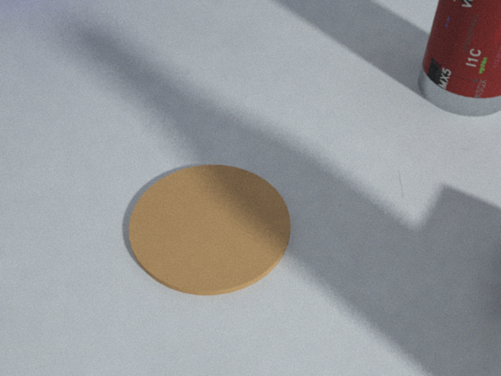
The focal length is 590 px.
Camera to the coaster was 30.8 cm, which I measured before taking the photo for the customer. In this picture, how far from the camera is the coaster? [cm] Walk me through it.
Distance = 30.8 cm (from the question)
Answer: 30.8 cm
